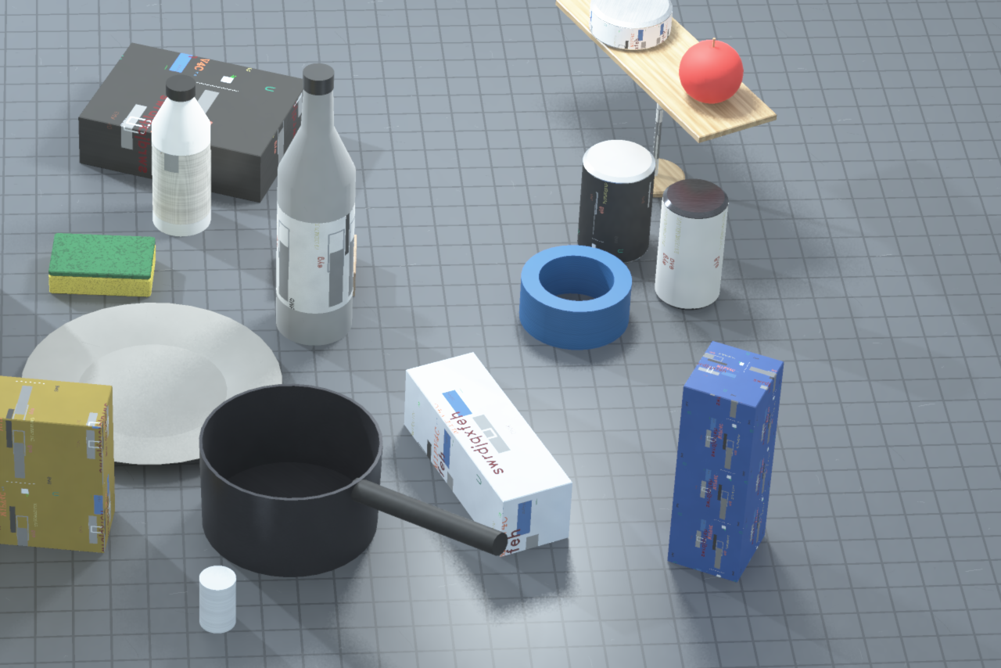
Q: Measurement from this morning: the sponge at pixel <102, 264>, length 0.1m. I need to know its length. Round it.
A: 0.1m, going by the figure you gave.
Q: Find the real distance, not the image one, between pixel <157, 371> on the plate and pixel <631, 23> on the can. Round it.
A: I get 0.6m.
